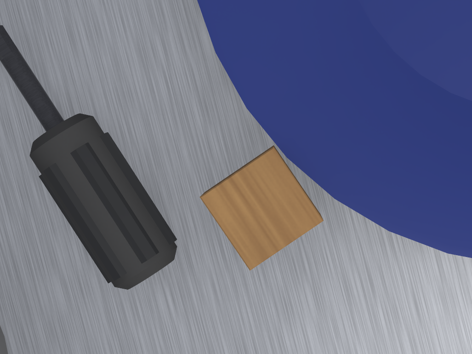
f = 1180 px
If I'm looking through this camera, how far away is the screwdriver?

371 mm

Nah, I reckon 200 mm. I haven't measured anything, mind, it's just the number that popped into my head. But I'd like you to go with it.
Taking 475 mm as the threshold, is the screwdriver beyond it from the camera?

No

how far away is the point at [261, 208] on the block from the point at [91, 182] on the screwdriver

54 mm

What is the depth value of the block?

369 mm

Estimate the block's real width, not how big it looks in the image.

28 mm

